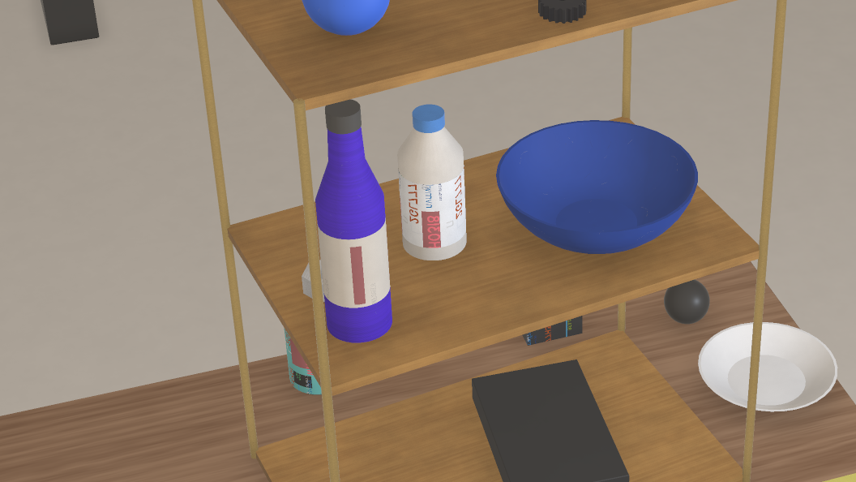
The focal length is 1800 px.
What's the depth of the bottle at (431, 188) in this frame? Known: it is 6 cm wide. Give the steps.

Real size = 6.0 cm, as given
Opposite edges: (399, 184), (464, 181)
Apparent size = sqrt((464 - 399)^2 + (184 - 181)^2) = 65 px
Depth = focal length * real size / apparent size = 1800 * 6.0 / 65 = 166.2 cm
